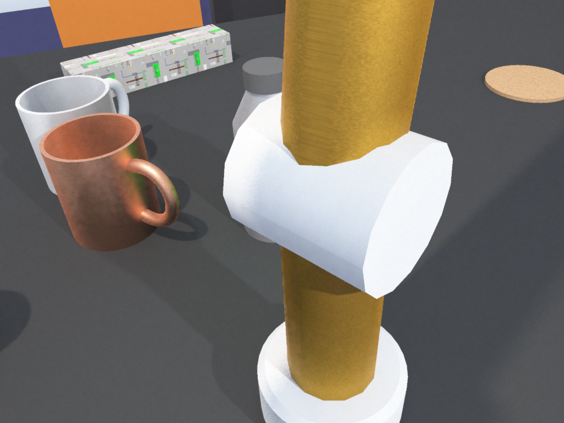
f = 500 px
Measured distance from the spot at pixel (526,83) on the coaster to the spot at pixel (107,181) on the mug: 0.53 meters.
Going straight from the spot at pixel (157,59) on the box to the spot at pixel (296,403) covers 0.543 meters.
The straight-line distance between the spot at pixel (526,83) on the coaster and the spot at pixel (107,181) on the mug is 0.53 meters.
